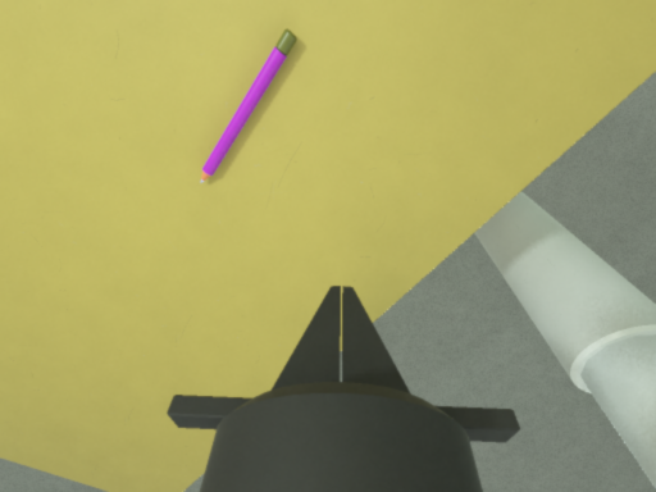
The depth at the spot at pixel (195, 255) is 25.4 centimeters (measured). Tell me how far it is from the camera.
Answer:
25.4 centimeters
